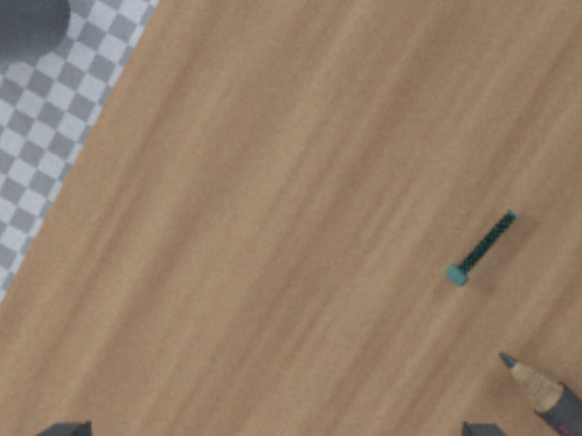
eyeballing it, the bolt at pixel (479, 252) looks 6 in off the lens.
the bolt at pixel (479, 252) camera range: 8.2 in.
